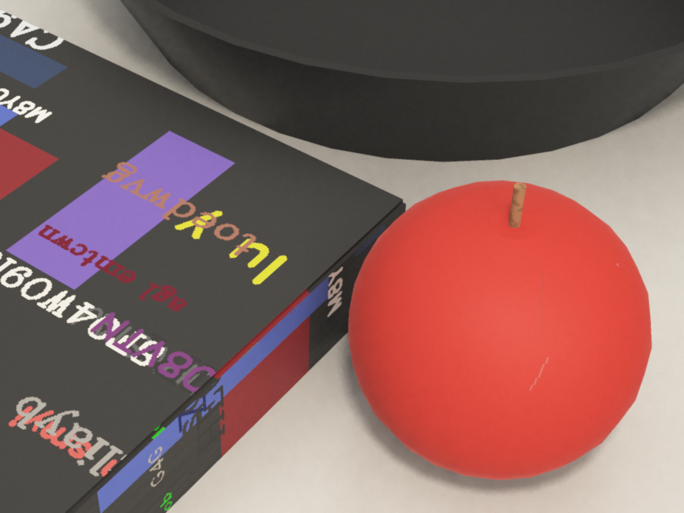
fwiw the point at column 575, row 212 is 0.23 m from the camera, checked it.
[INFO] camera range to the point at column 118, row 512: 0.22 m.
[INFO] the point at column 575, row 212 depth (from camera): 0.23 m.
